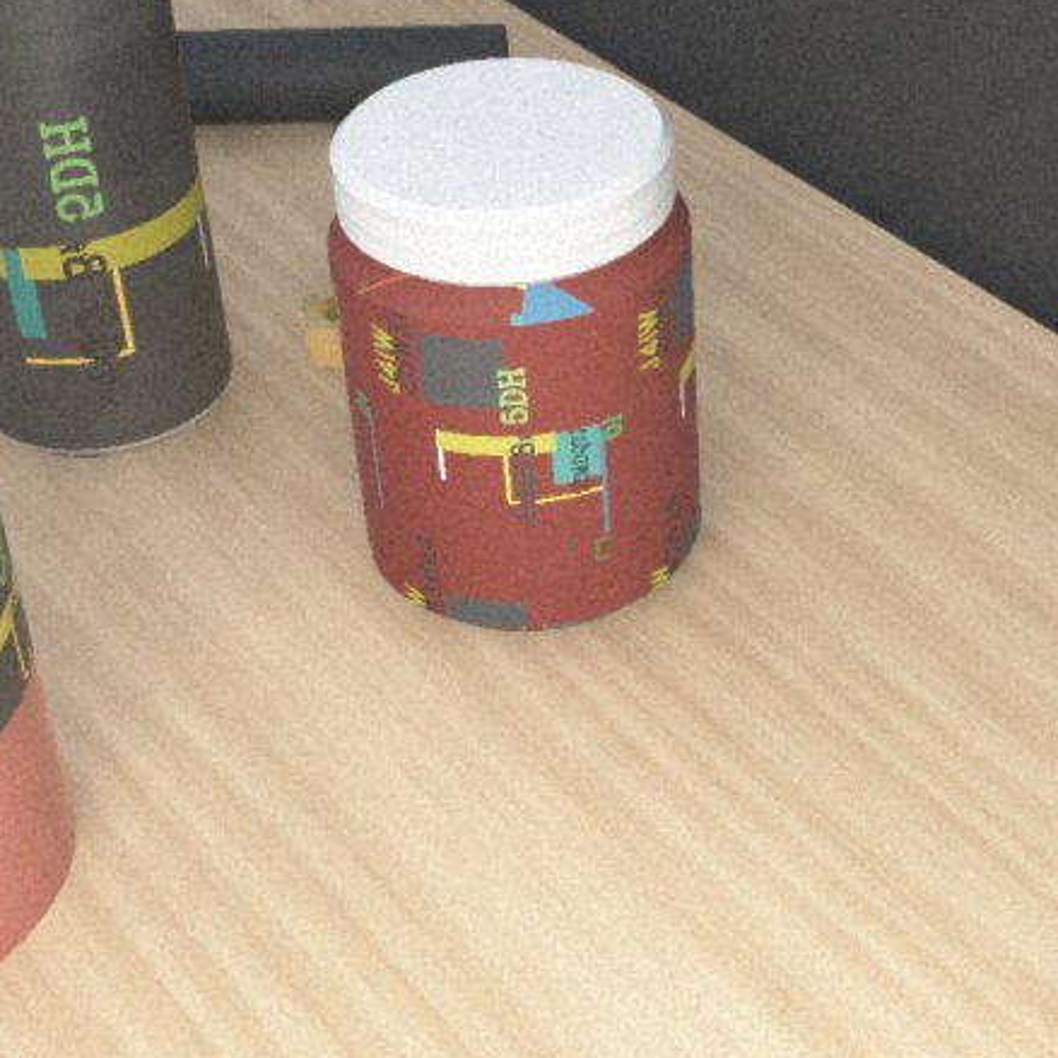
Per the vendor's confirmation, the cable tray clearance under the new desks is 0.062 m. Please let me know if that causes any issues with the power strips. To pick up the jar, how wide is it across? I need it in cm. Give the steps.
Depth ≈ 41.8 cm
Endpoints: (346, 369), (692, 320)
Size in the image = sqrt((692 - 346)^2 + (369 - 320)^2) = 349 px
Focal length ≈ 2310 px
True size = depth * size in the image / focal length = 41.8 * 349 / 2310 = 6.3 cm
